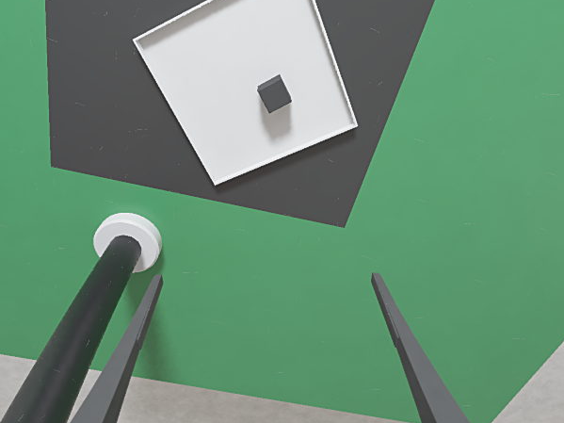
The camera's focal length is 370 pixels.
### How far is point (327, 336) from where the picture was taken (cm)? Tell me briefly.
63.1 centimetres from the camera.

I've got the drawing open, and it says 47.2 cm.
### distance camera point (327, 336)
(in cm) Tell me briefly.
47.2 centimetres from the camera.

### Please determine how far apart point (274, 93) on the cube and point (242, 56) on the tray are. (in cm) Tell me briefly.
I get 4.3 centimetres.

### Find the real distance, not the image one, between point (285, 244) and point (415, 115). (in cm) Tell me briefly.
I get 18 centimetres.

